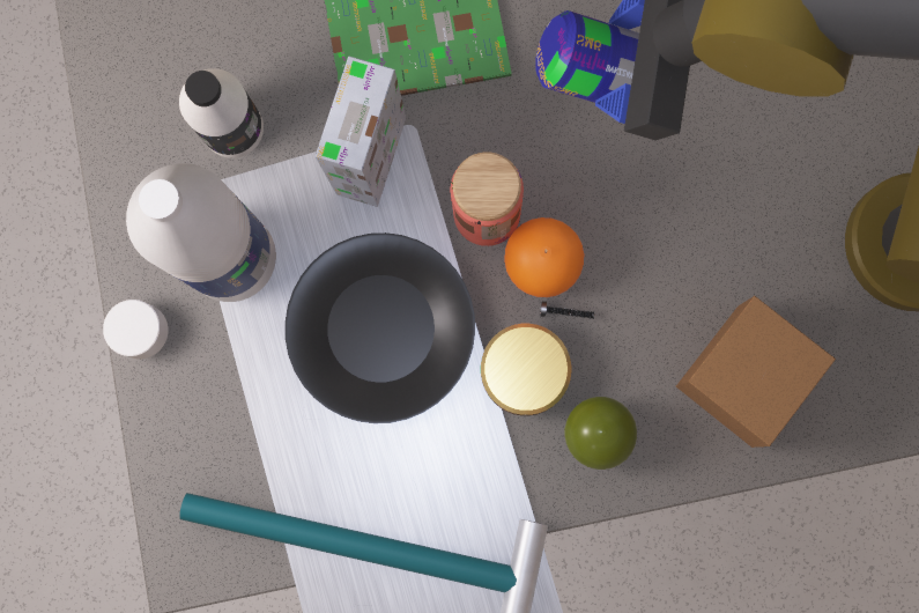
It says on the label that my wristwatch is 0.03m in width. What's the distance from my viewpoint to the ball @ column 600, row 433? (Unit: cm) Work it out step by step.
Real size ≈ 6.4 cm
Endpoints: (565, 433), (636, 433)
Size in the image = 636 - 565 = 71 px
Focal length ≈ 1430 px
Distance = focal length × real size / size in the image = 1430 × 6.4 / 71 = 128.9 cm
